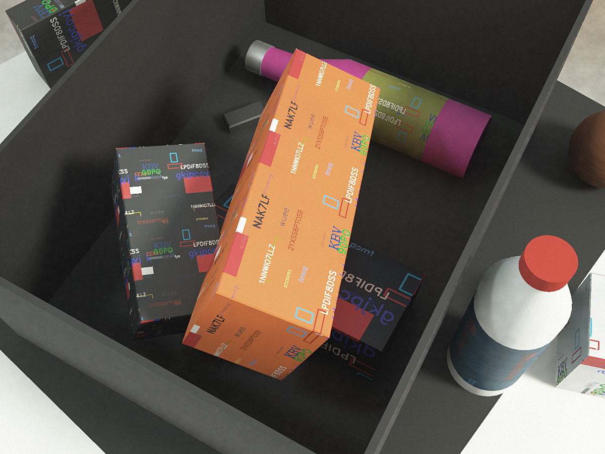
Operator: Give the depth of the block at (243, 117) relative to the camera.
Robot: 657 mm.
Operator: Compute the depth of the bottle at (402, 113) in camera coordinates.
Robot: 601 mm.
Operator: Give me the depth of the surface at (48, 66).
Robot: 673 mm.
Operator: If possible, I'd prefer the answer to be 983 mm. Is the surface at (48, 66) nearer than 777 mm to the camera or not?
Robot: Yes.
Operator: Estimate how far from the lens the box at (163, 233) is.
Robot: 458 mm.
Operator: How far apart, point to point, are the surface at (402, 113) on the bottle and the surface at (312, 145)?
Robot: 175 mm.
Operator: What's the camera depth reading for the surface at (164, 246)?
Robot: 456 mm.
